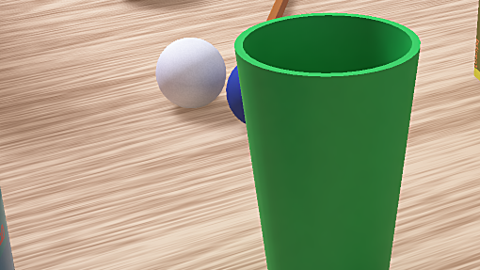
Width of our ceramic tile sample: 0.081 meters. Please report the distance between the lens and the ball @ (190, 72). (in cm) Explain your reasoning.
Physical size ≈ 3.9 cm
Opposite edges: (155, 72), (225, 72)
Apparent size = 225 − 155 = 70 px
Focal length ≈ 1040 px
Distance = focal length × physical size / apparent size = 1040 × 3.9 / 70 = 57.9 cm
